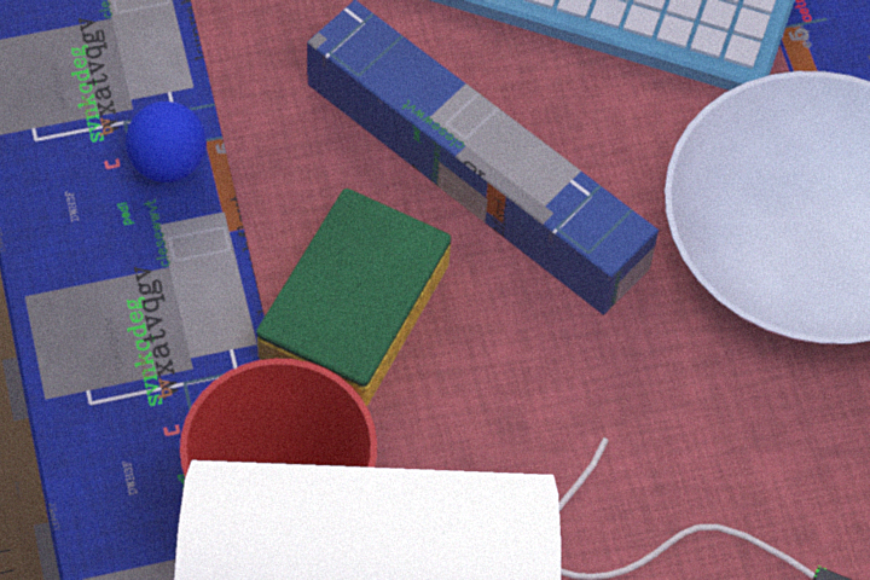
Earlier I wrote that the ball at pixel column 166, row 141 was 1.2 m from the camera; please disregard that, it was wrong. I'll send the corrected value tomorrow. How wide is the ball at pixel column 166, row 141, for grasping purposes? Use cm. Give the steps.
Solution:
Distance from the camera ≈ 129.3 cm
Opposite edges: (126, 141), (206, 141)
Apparent span = 206 - 126 = 80 px
Focal length ≈ 2470 px
True span = distance from the camera * apparent span / focal length = 129.3 * 80 / 2470 = 4.2 cm
